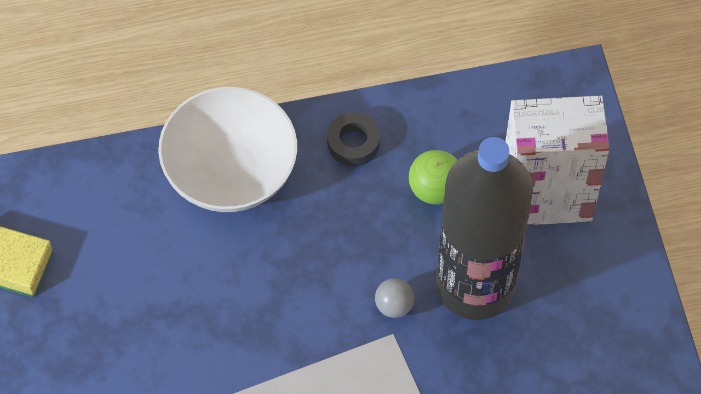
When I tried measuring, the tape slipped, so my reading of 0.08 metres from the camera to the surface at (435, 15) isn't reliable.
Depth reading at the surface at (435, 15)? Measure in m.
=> 3.25 metres.
